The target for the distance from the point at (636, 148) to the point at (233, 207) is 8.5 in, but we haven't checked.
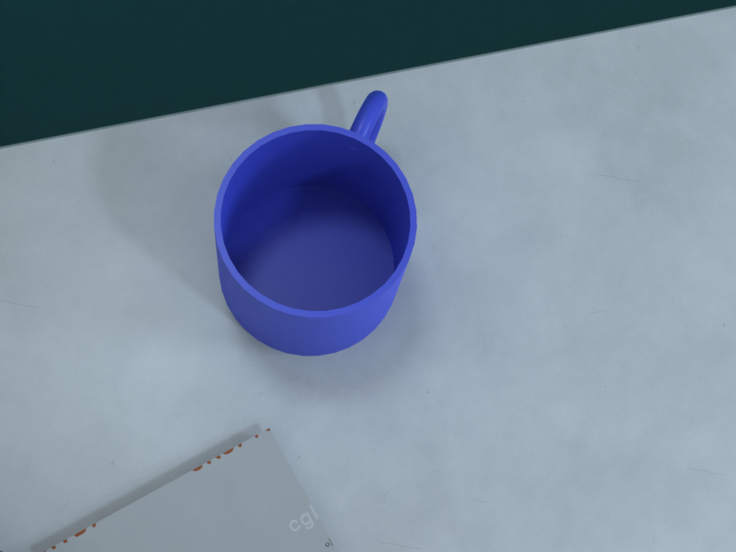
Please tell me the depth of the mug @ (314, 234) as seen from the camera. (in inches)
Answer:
27.5 in
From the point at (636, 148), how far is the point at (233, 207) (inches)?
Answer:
8.6 in
